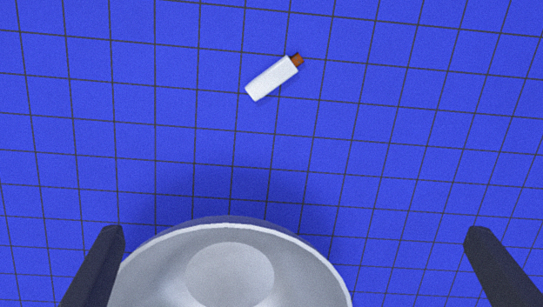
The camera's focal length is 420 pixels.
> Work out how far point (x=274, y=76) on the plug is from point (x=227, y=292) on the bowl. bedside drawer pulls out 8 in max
About 7 in apart.
